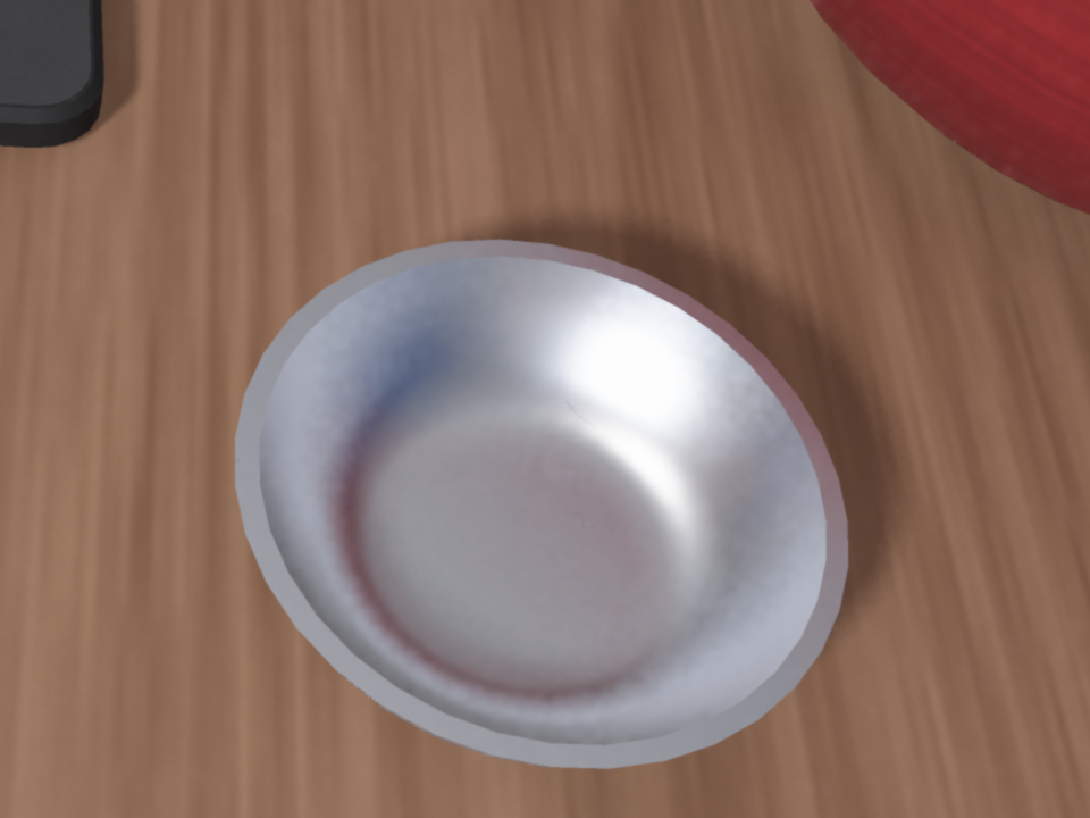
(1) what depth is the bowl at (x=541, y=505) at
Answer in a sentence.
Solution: It's 27.7 centimetres away.
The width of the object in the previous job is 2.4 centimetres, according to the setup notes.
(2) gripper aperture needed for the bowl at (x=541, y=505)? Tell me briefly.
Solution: The bowl at (x=541, y=505): about 7.9 centimetres.
